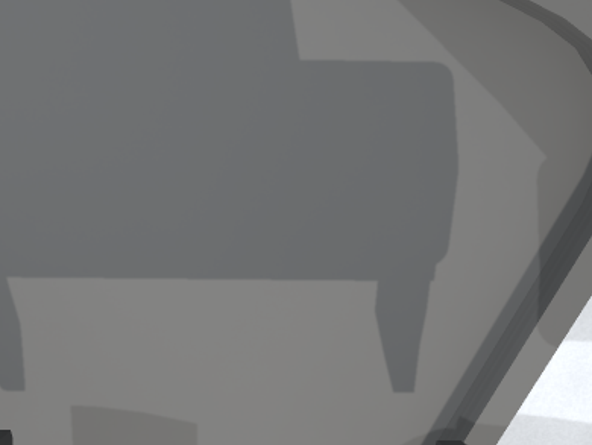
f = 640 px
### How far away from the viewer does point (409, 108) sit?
5.5 in

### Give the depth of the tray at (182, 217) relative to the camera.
5.5 in

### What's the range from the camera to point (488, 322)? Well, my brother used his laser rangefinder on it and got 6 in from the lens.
6 in

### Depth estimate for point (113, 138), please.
5.2 in

